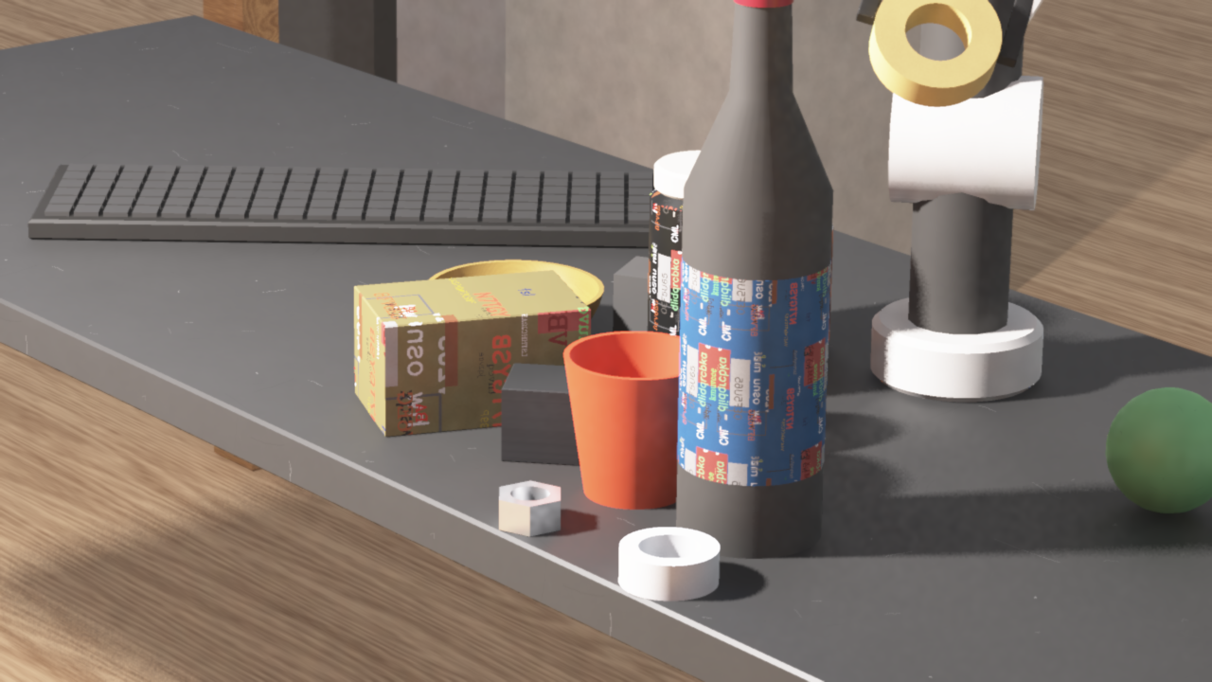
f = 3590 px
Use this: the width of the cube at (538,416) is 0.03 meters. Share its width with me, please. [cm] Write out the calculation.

Physical span ≈ 3.0 cm (given)
No estimate is needed, so the answer is 3.0 cm.
